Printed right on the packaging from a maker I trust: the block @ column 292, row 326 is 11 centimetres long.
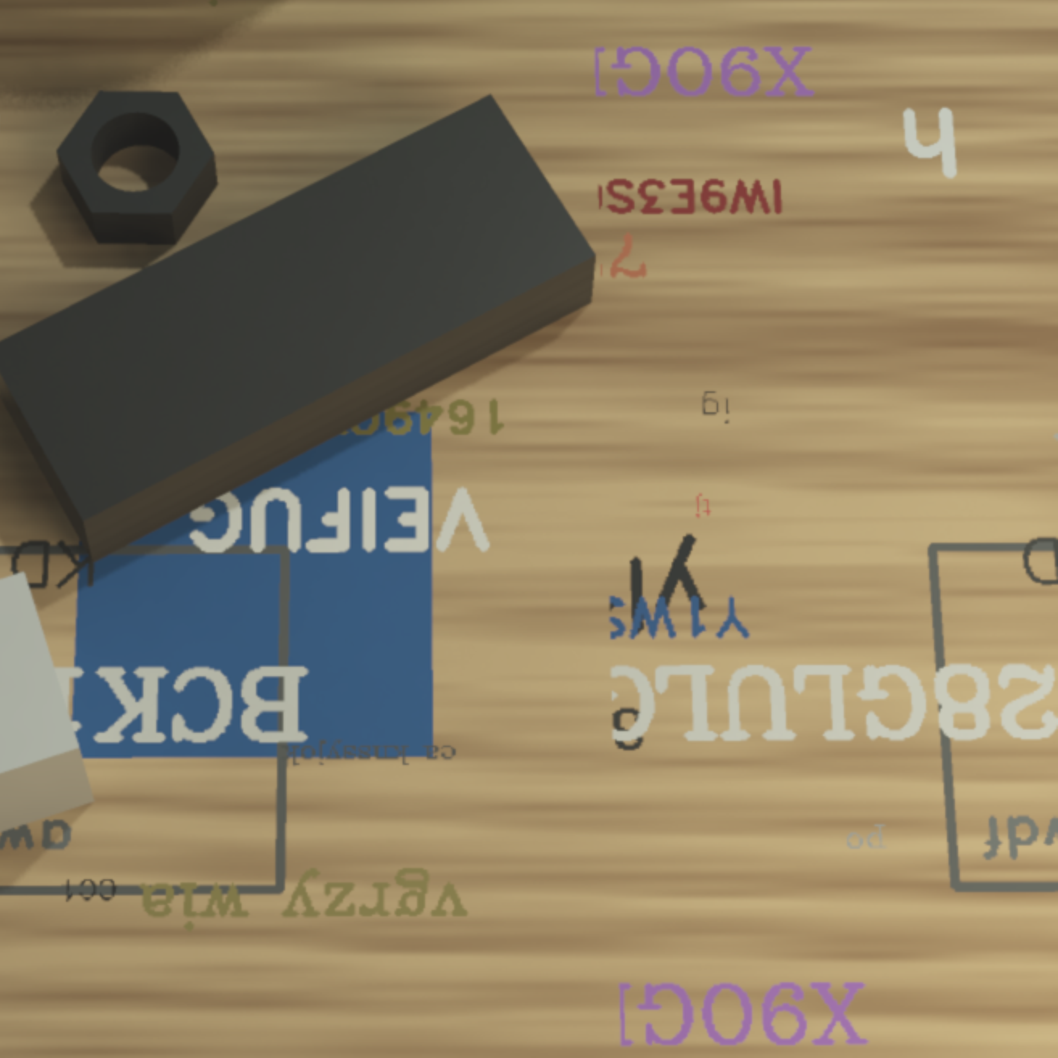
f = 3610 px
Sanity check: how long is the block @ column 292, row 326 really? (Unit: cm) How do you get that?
True span ~ 11.0 cm (given)
No estimate is needed, so the answer is 11.0 cm.
